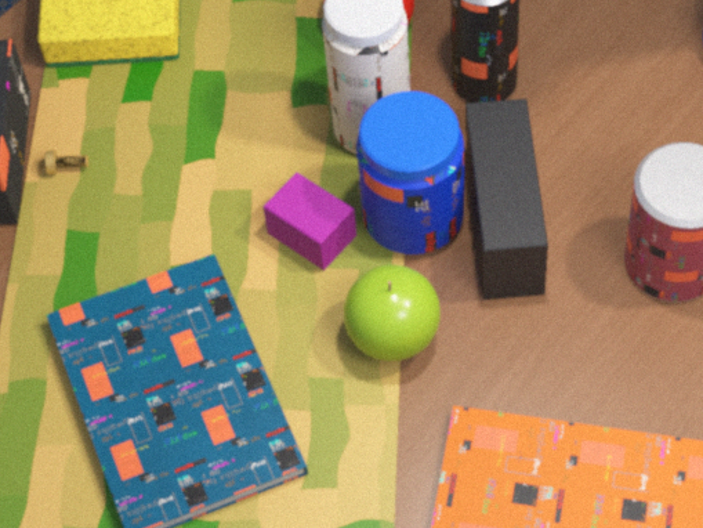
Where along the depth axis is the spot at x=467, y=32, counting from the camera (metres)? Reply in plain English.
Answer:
Depth: 1.38 m.
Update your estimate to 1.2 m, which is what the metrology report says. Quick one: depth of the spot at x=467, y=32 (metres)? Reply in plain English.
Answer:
1.2 m, going by the figure you gave.
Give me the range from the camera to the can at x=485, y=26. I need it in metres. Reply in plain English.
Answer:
Depth: 1.19 m.
